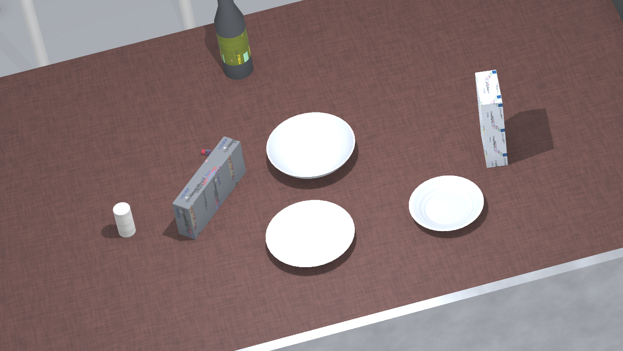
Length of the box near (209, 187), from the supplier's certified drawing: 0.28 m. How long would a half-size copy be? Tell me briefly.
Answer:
Going by the figure you gave, it's 0.14 m.
